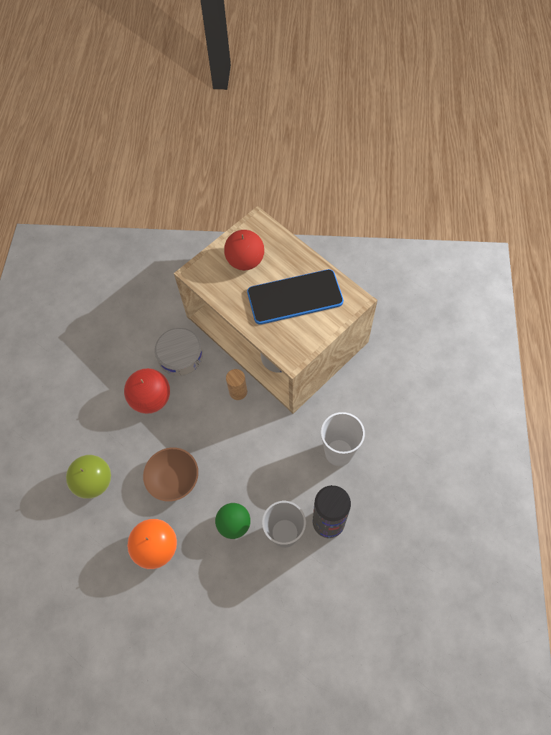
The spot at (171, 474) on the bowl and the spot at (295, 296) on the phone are 14.4 inches apart.
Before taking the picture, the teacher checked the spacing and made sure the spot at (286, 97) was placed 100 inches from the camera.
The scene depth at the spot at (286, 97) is 100 inches.
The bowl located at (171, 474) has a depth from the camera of 42.8 inches.
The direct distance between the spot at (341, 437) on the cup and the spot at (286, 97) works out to 73.6 inches.
